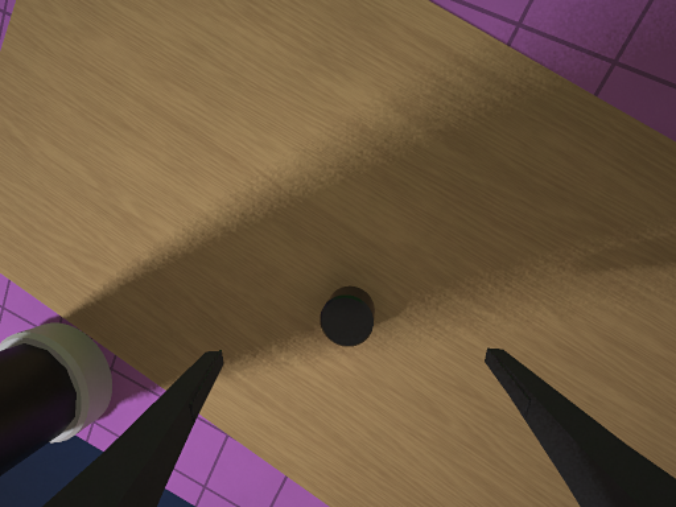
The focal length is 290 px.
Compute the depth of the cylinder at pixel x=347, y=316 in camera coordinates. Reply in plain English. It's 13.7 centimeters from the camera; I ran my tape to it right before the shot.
You said it's 13.7 centimeters.
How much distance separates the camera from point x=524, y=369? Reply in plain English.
8.8 centimeters.
